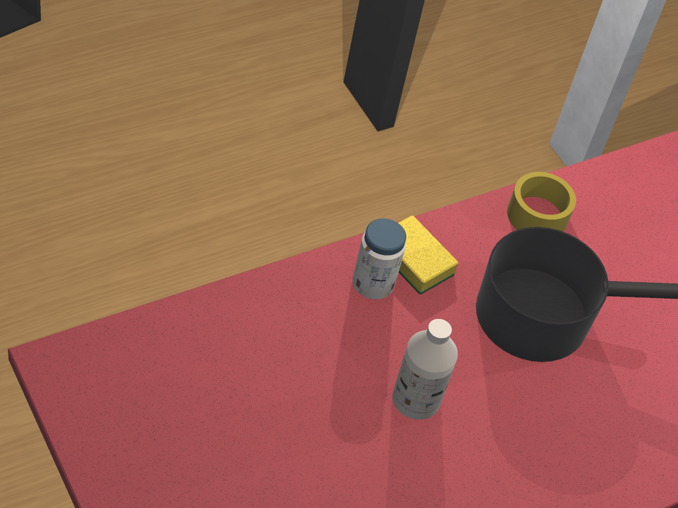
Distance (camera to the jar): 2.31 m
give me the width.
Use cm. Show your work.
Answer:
Distance ≈ 231.0 cm (given)
Edge pixels: (358, 253), (400, 264)
Size in the image = sqrt((400 - 358)^2 + (264 - 253)^2) = 43 px
Focal length ≈ 1400 px
True size = distance * size in the image / focal length = 231.0 * 43 / 1400 = 7.1 cm
